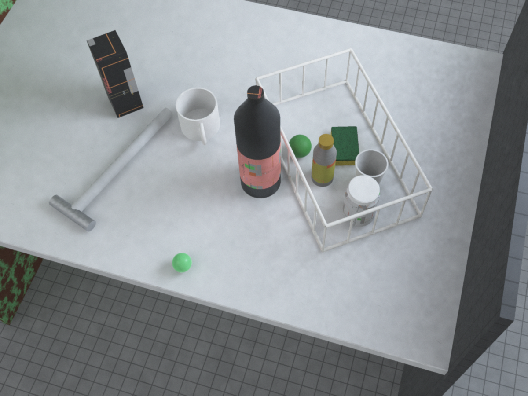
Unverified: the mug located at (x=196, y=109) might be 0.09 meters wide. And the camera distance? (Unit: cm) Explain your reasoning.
Physical size ≈ 8.8 cm
Endpoints: (178, 119), (218, 113)
Apparent size = √((218 - 178)² + (119 - 113)²) = 40 px
Focal length ≈ 660 px
Depth = focal length × physical size / apparent size = 660 × 8.8 / 40 = 145.2 cm
